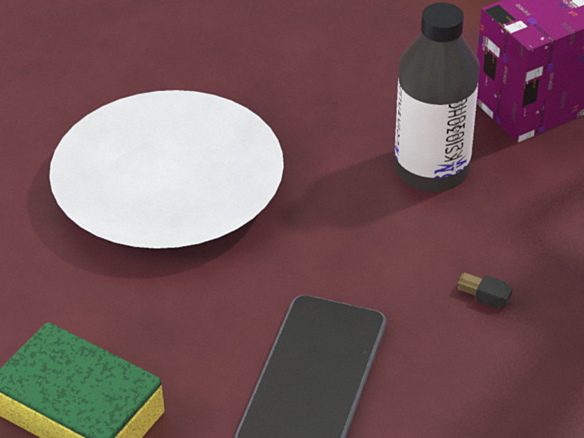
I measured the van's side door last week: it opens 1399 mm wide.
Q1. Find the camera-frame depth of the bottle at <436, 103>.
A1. The distance between the lens and the bottle at <436, 103> is 1110 mm.

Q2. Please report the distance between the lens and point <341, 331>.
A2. The camera sees point <341, 331> at a depth of 1060 mm.

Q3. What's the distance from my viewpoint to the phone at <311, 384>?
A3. The distance between the lens and the phone at <311, 384> is 1027 mm.

